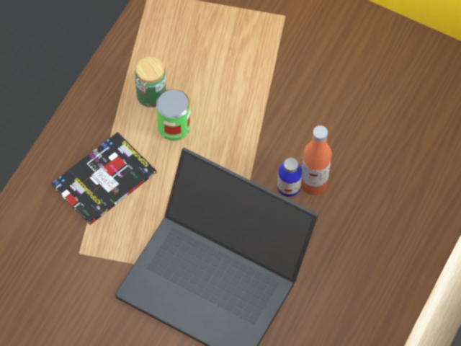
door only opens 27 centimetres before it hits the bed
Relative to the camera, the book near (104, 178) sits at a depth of 349 centimetres.
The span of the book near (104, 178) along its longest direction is 19 centimetres.
